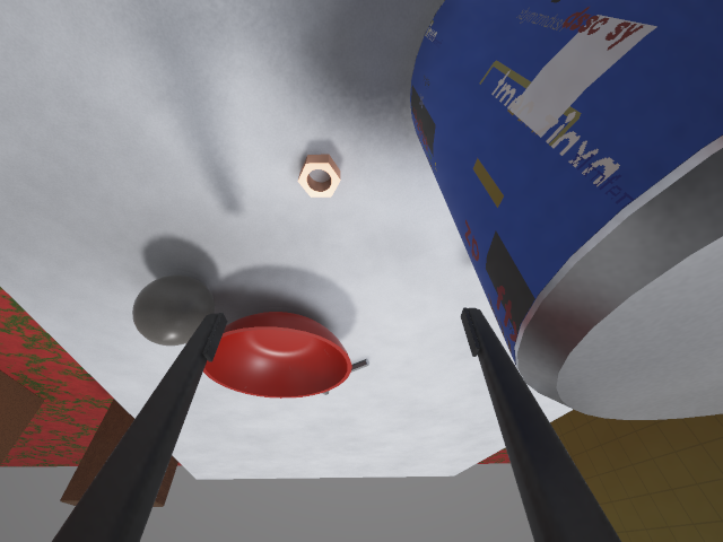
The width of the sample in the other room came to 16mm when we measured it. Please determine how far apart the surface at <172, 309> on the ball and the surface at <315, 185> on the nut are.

97mm

